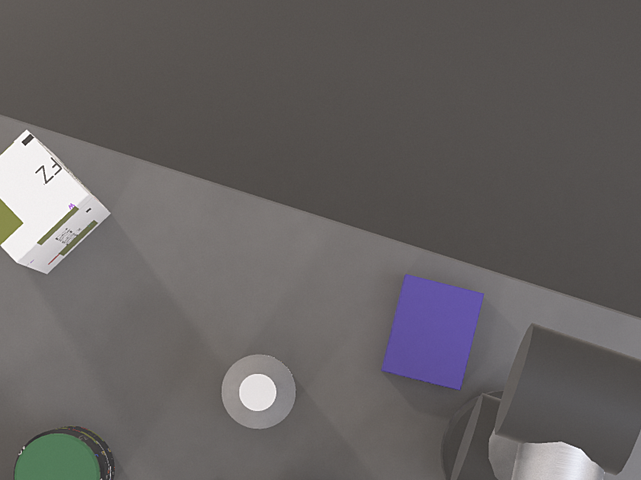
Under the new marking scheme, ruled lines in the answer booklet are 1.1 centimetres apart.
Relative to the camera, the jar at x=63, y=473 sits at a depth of 180 centimetres.
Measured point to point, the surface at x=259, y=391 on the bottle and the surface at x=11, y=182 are 26 centimetres apart.
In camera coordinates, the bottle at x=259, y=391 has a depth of 177 centimetres.
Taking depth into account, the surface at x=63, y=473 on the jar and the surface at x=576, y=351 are 47 centimetres apart.
